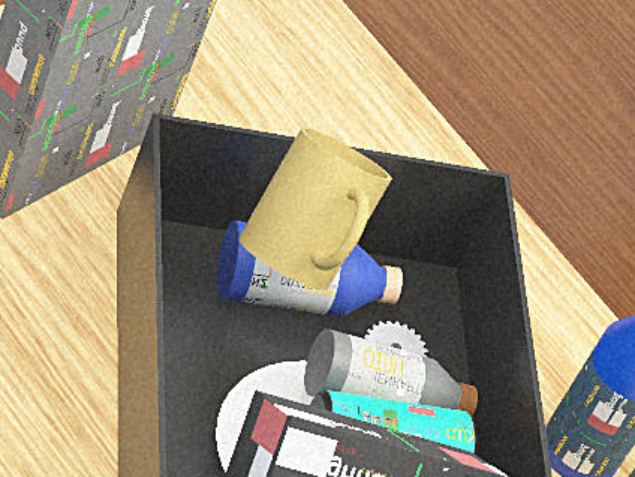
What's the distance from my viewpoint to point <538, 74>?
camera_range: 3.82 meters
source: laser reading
The camera is 3.82 meters from point <538, 74>.

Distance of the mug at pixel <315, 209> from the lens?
Depth: 1.97 meters.

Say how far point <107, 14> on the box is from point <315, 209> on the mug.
0.22 meters

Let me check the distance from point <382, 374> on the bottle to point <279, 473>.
I get 0.2 meters.

